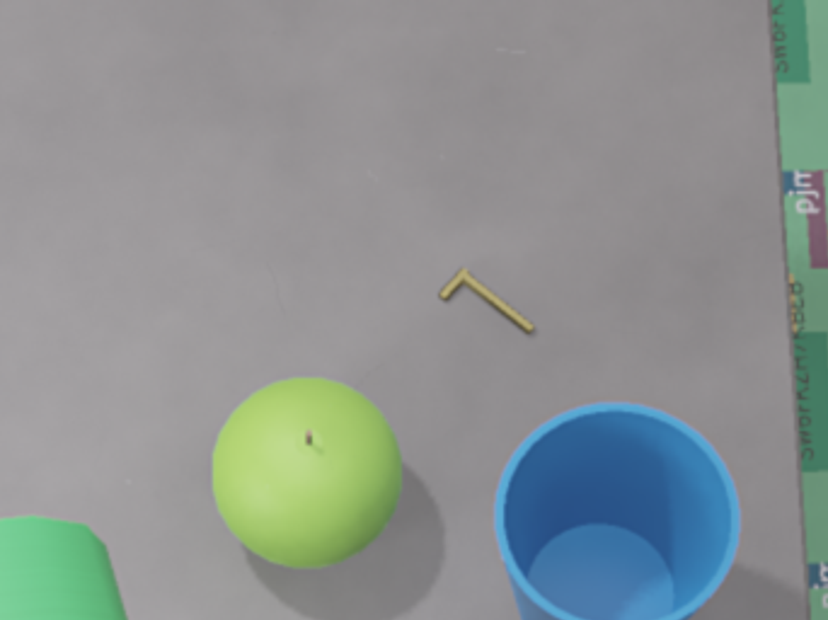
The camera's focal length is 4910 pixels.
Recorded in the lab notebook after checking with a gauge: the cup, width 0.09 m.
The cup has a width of 0.09 m.
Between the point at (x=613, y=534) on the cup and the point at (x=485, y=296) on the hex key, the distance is 0.11 m.
